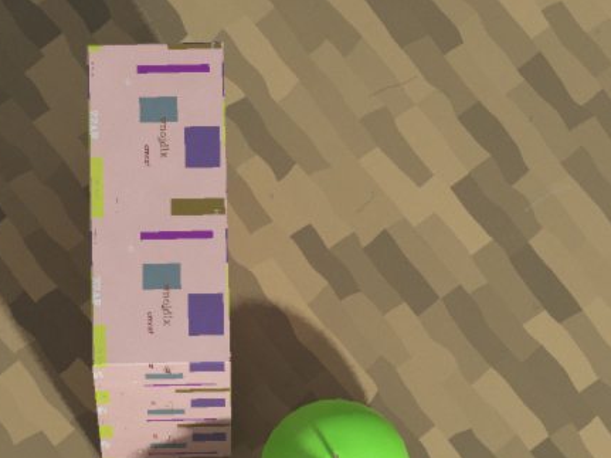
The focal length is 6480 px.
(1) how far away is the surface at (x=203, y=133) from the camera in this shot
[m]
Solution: 2.96
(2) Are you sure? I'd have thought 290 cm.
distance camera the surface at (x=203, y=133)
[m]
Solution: 2.96
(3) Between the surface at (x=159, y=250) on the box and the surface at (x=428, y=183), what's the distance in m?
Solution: 0.27
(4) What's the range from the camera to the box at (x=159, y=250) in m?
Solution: 2.95
